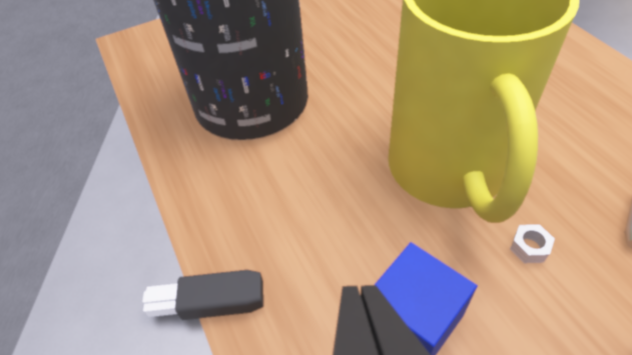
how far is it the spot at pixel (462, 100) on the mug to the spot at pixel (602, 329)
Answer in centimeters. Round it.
12
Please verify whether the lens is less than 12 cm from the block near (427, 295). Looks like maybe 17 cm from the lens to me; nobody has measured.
No
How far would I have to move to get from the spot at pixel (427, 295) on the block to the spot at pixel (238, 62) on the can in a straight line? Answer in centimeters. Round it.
14
